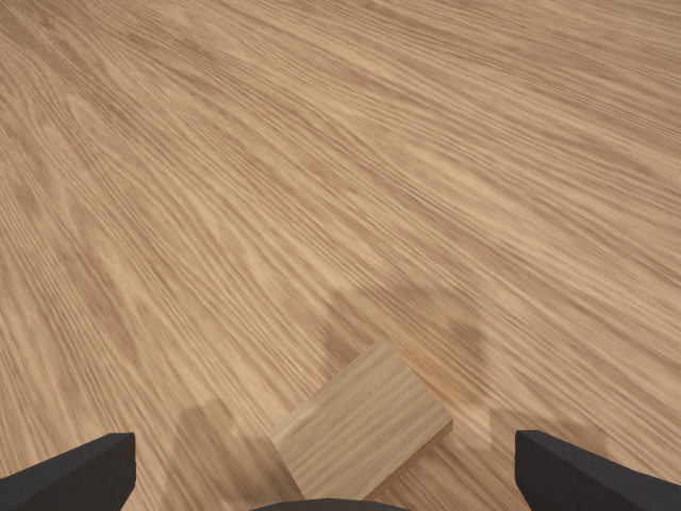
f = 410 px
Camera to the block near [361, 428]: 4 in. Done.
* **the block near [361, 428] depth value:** 4 in.
